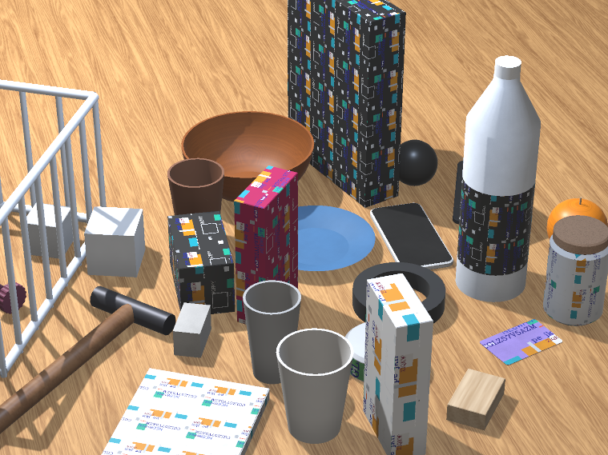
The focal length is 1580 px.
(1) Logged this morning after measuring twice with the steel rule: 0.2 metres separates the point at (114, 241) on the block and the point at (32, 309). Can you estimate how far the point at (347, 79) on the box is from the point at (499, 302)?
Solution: around 0.5 metres
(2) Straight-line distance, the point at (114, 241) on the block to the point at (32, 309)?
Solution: 0.2 metres
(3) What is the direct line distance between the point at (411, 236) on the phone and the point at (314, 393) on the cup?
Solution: around 0.6 metres
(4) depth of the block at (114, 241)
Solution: around 2.7 metres
